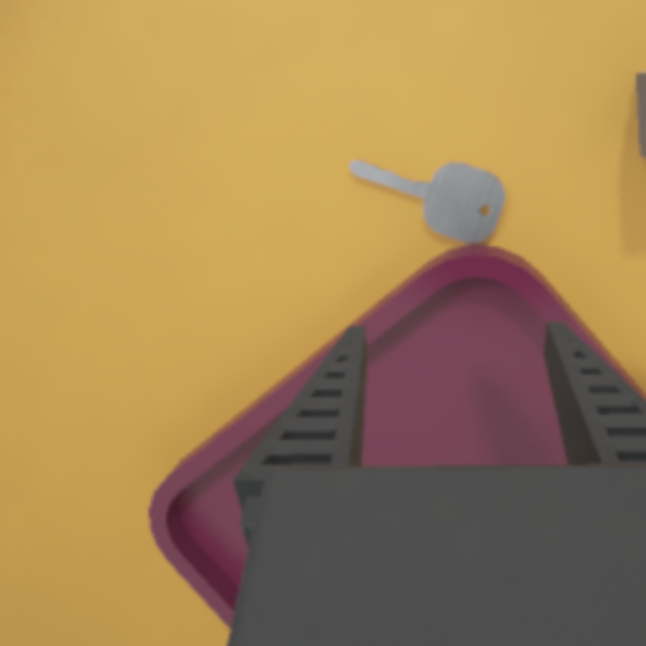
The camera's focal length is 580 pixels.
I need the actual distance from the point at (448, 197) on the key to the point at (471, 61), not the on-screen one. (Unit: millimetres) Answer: 47mm.
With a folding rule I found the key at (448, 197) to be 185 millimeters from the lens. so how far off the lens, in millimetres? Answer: 185mm.
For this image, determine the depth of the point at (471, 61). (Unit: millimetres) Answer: 168mm.
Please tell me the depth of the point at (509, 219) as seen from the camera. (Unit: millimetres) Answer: 185mm.
